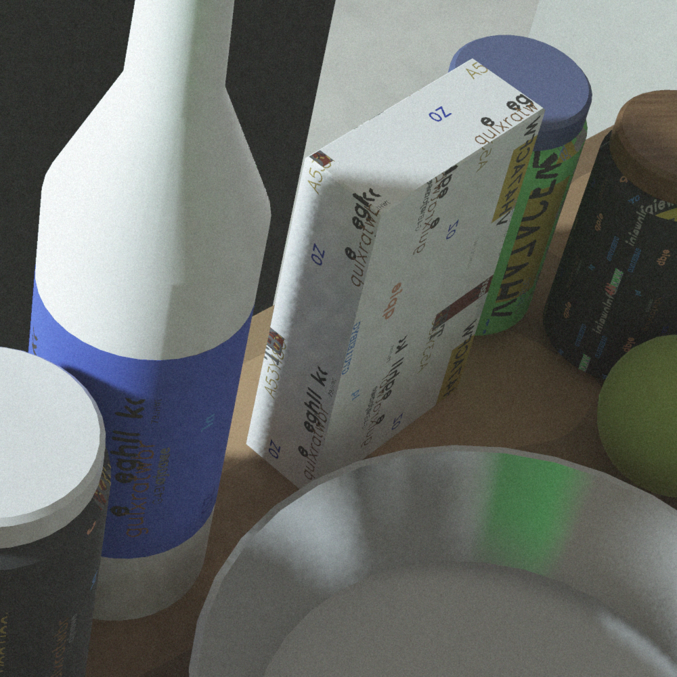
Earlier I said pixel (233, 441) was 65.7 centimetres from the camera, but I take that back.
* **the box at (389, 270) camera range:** 74.9 centimetres.
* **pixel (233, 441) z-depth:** 84.4 centimetres.
